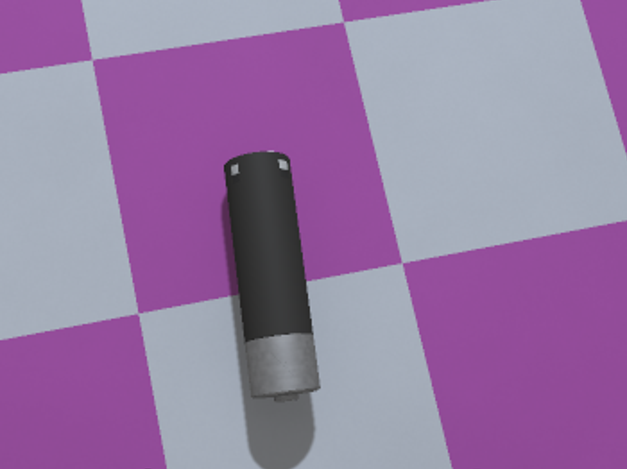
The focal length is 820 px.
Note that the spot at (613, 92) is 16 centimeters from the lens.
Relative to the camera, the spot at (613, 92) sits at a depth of 16 centimeters.
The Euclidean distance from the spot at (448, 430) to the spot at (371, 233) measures 4 centimeters.
